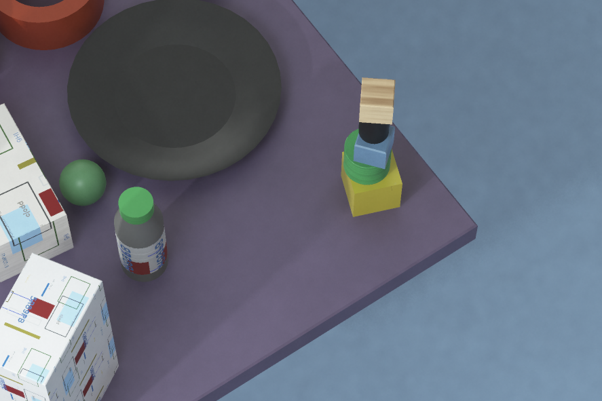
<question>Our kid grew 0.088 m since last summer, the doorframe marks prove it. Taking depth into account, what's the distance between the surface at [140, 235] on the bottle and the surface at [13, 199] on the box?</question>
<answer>0.13 m</answer>
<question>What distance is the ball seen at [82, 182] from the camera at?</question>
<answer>1.74 m</answer>
